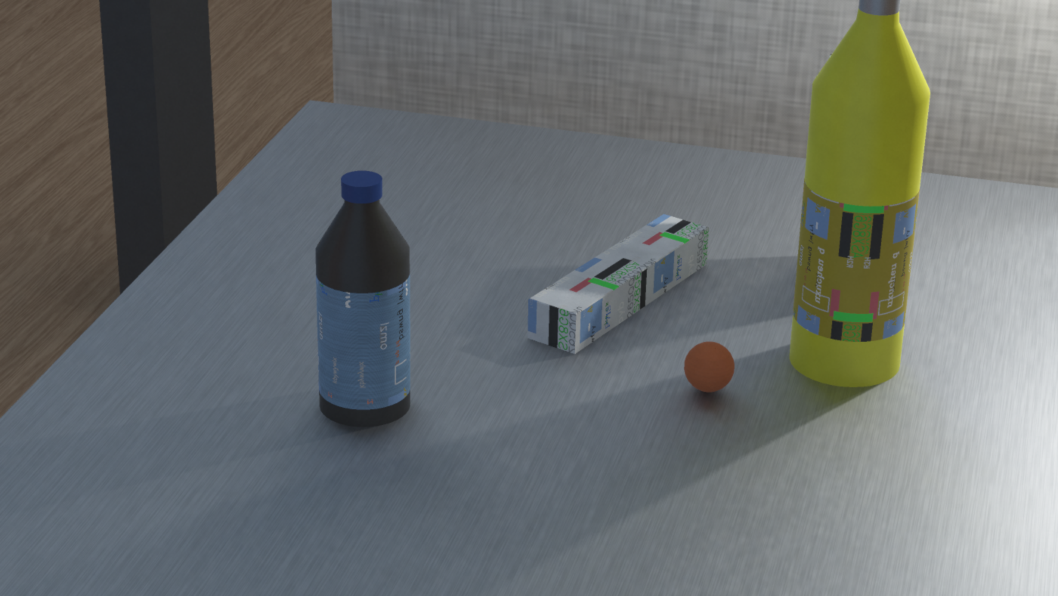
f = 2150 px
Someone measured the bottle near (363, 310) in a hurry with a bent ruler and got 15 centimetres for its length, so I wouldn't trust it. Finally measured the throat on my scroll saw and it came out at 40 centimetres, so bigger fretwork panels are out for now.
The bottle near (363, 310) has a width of 7 centimetres.
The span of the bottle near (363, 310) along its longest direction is 19 centimetres.
